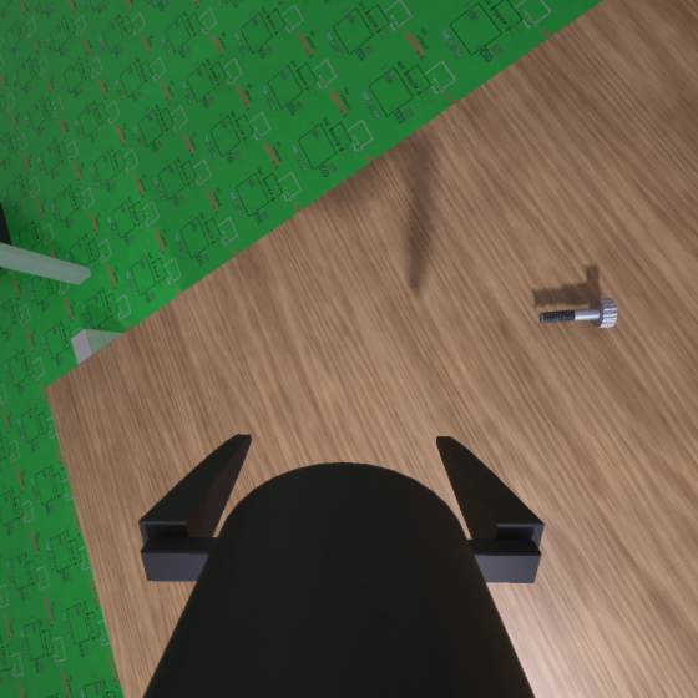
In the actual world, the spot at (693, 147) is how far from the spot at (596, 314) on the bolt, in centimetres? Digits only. 12.6
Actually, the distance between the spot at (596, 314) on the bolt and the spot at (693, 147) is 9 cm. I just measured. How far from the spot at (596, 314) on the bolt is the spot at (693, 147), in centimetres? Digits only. 9
